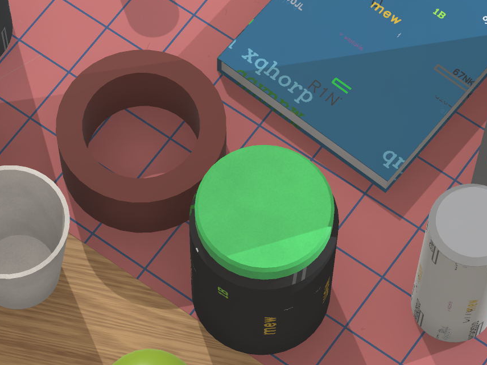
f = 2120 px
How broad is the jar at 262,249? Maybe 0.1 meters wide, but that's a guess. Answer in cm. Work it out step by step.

Depth ≈ 125.6 cm
Endpoints: (190, 250), (335, 250)
Apparent size = 335 − 190 = 145 px
Real size = depth × apparent size / focal length = 125.6 × 145 / 2120 = 8.6 cm
